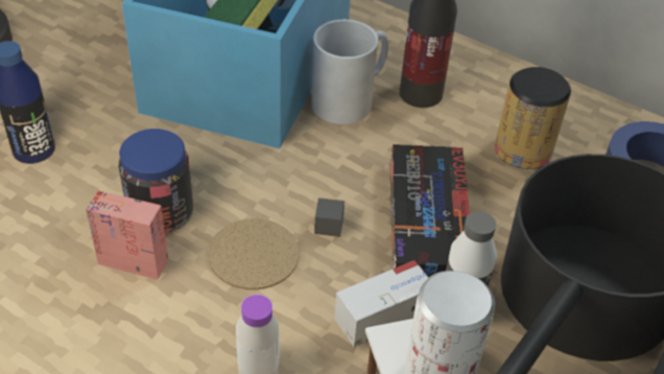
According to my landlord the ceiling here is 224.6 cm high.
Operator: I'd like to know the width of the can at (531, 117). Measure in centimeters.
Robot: 7.2 centimetres
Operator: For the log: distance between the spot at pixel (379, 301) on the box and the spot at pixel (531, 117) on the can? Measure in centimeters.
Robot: 31.7 centimetres
